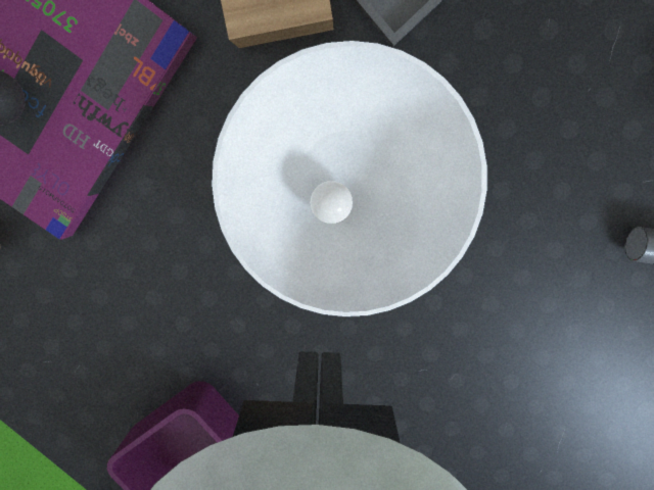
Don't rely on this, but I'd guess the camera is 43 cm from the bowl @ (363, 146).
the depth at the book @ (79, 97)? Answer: ~34.2 cm
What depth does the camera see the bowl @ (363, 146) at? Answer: ~35.6 cm
